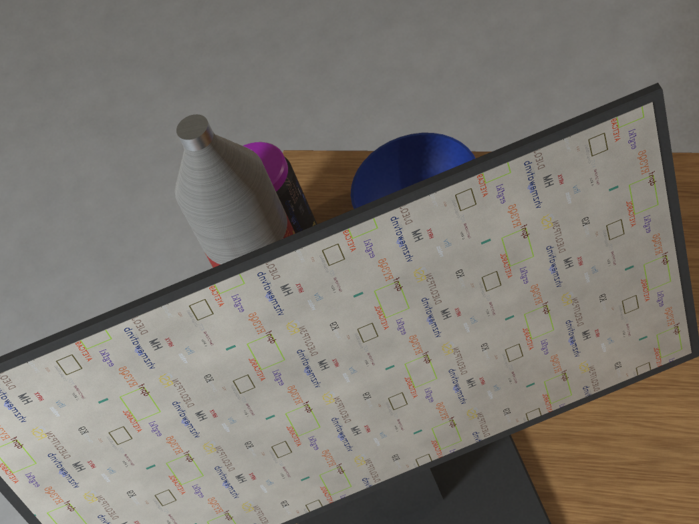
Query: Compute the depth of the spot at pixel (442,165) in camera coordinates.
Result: 1.72 m
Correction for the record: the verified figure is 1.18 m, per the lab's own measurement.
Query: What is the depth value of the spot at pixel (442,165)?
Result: 1.18 m
